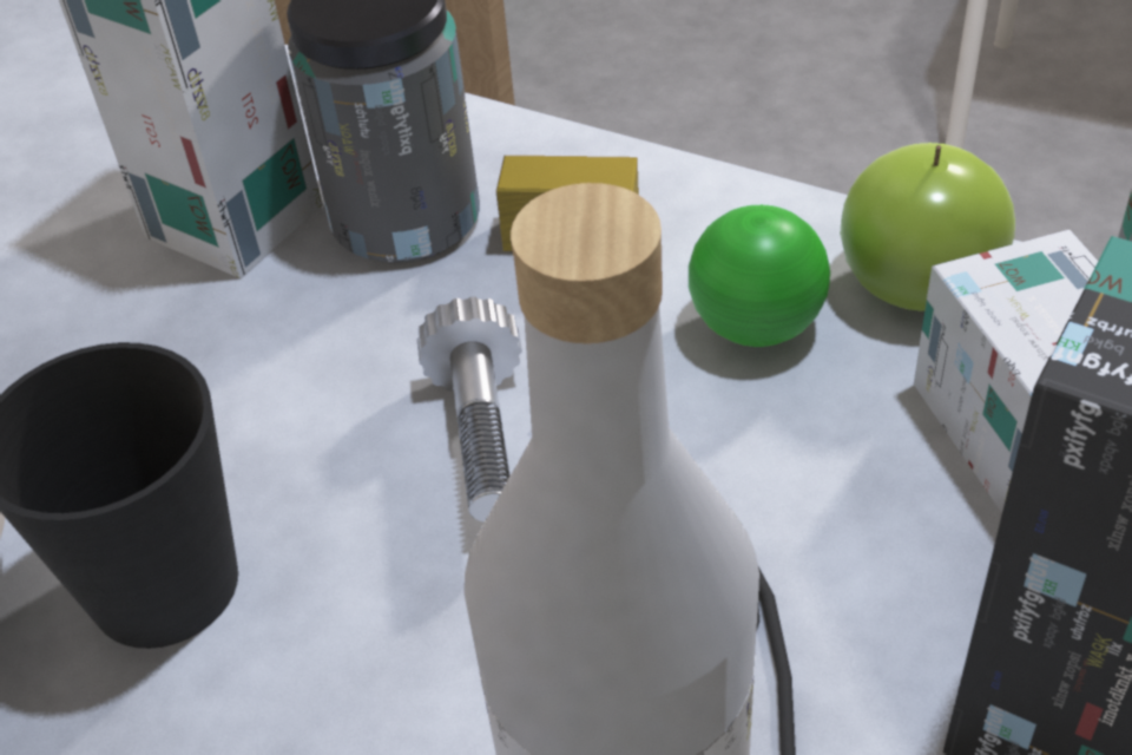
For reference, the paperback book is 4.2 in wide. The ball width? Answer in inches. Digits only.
2.6
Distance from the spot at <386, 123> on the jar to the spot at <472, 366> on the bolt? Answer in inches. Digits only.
5
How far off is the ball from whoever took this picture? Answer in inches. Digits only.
24.9
